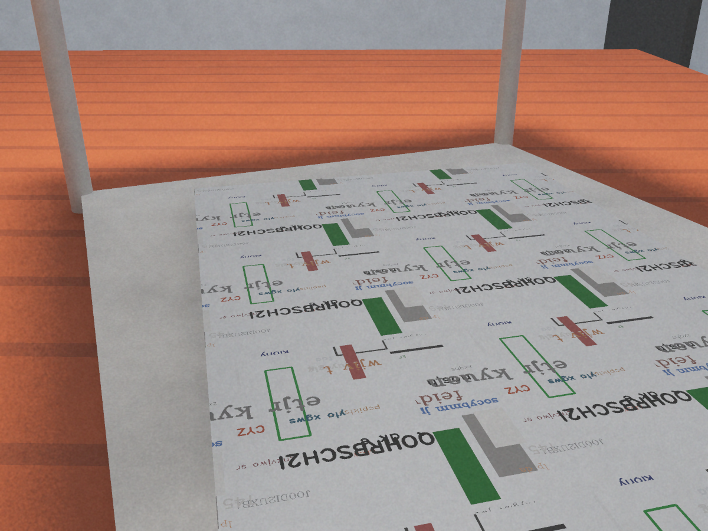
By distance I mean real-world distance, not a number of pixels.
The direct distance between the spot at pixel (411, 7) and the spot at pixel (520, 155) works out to 274 cm.
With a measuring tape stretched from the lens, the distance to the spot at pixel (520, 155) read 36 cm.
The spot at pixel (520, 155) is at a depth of 36 cm.
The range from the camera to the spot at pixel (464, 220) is 25 cm.
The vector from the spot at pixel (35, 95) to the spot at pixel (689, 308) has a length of 55 cm.
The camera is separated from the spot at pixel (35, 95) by 57 cm.
